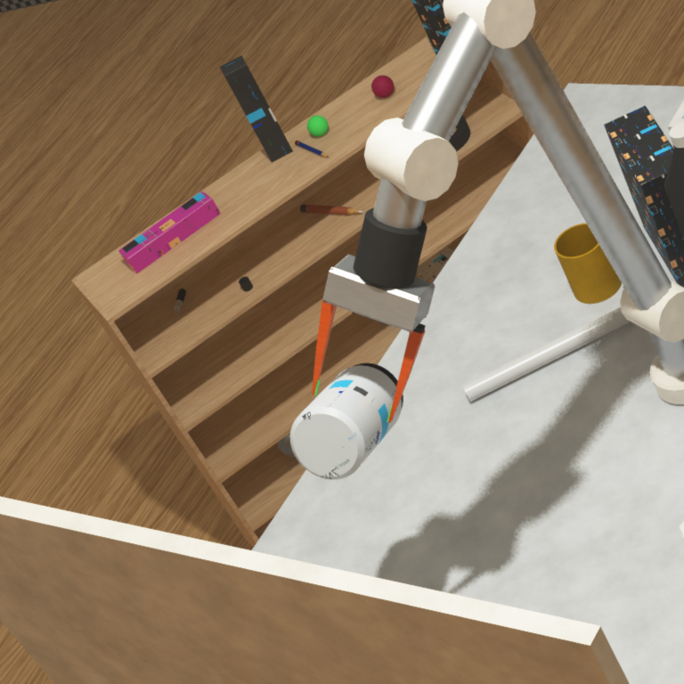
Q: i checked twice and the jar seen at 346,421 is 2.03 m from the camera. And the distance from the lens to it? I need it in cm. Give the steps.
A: Depth ~ 203.0 cm (your figure)
There's nothing to calculate: the depth is 203.0 cm.
